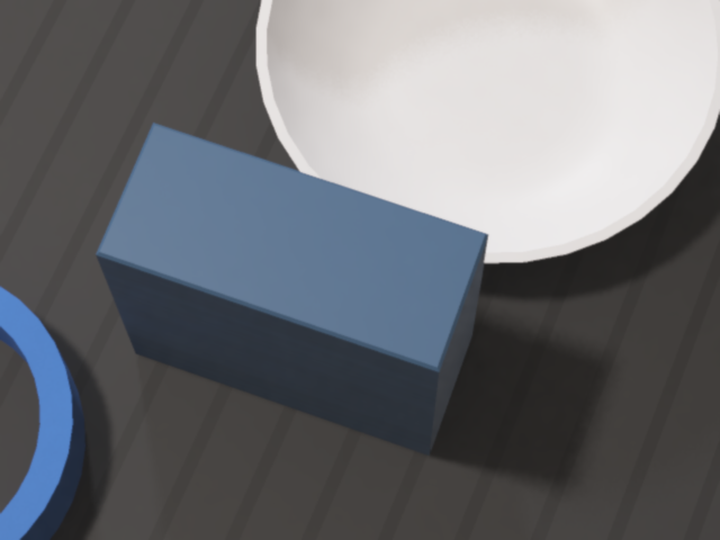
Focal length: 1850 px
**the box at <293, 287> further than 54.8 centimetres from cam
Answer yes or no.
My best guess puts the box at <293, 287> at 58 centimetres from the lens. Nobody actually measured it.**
No

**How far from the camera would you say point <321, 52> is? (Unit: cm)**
55.5 centimetres

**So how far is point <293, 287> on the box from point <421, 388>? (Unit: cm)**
4.2 centimetres

